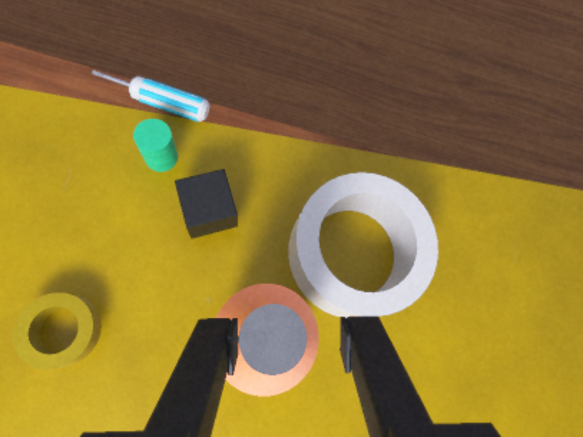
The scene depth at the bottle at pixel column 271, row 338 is 18.2 centimetres.
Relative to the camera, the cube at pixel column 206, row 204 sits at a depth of 30.8 centimetres.
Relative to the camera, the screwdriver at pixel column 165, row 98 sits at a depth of 34.7 centimetres.
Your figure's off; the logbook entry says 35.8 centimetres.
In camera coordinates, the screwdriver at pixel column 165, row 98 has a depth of 35.8 centimetres.
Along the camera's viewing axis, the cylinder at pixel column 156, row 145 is 32.2 centimetres out.
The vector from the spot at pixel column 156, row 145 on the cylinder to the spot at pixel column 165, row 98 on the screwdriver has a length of 5.9 centimetres.
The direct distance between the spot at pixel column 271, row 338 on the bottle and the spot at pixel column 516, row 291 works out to 28.5 centimetres.
